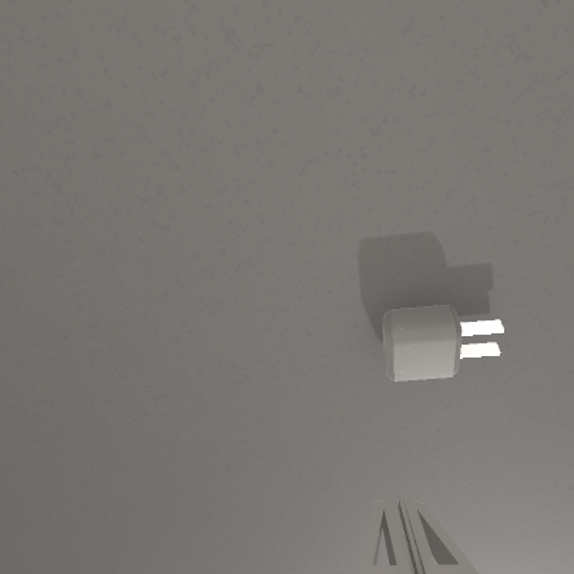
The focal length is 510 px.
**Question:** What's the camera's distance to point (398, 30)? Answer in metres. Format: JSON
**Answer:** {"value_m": 0.151}

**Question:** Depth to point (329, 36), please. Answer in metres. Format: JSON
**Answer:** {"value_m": 0.153}

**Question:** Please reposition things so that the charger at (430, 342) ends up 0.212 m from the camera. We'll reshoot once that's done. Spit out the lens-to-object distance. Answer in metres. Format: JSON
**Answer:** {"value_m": 0.196}

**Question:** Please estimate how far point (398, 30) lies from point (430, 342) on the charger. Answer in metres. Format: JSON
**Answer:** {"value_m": 0.109}

